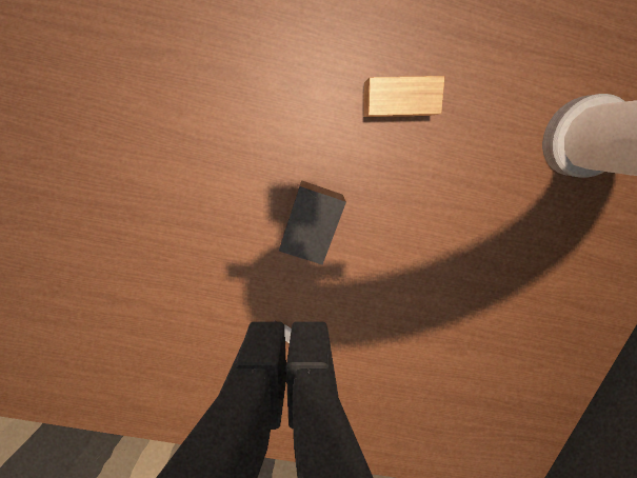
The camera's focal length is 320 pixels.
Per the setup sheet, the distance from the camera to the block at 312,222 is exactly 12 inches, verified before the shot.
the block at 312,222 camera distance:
12 inches.
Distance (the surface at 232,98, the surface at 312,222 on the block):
6 inches.
